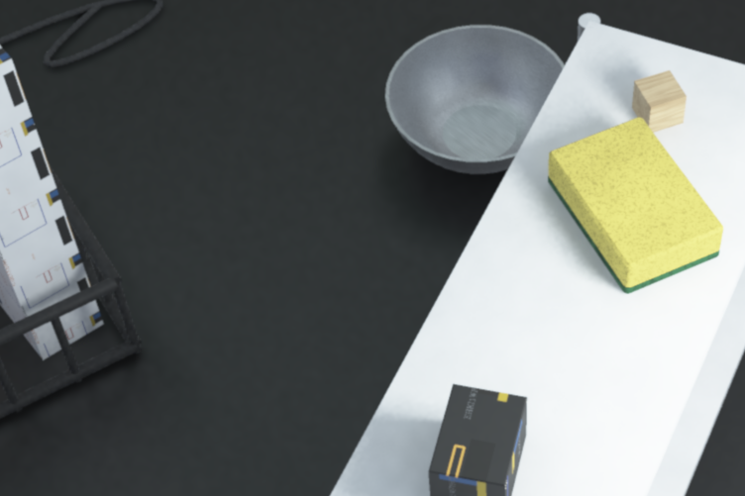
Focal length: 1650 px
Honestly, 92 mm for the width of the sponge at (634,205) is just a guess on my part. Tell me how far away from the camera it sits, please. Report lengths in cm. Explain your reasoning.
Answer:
Physical size ≈ 7.6 cm
Opposite edges: (585, 237), (681, 171)
Apparent size = √((681 − 585)² + (237 − 171)²) = 116 px
Depth = focal length × physical size ÷ apparent size = 1650 × 7.6 ÷ 116 = 108.1 cm
